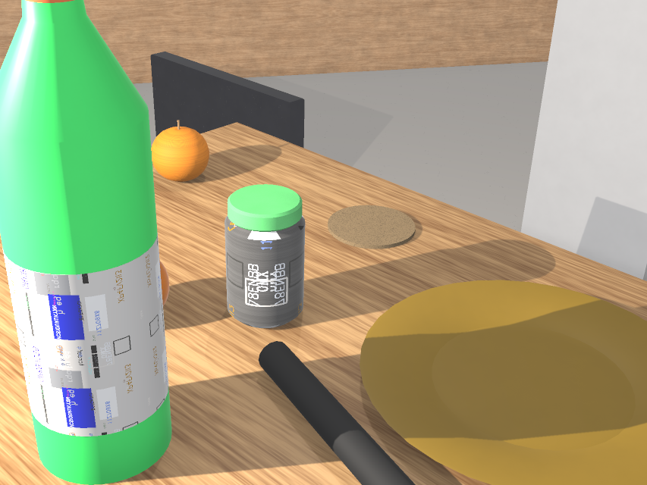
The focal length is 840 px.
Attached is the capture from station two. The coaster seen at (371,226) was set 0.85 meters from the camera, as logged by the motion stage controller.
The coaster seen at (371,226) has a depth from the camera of 0.85 meters.
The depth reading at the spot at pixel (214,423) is 0.59 meters.
